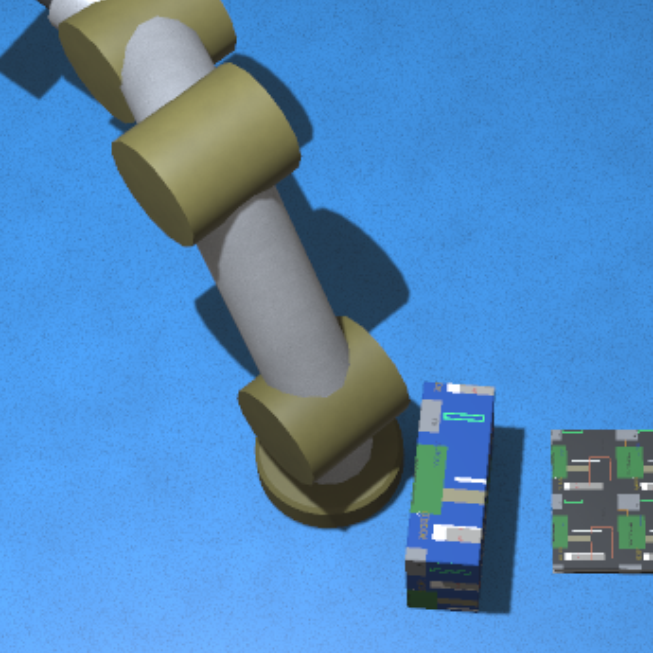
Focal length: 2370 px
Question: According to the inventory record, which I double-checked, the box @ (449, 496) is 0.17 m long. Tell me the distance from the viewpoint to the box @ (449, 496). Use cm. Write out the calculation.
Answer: Physical span = 17.0 cm (from the question)
Endpoints: (439, 608), (459, 385)
Span in pixels = √((459 - 439)² + (608 - 385)²) = 224 px
Distance from the camera = focal length × physical span / span in pixels = 2370 × 17.0 / 224 = 179.9 cm
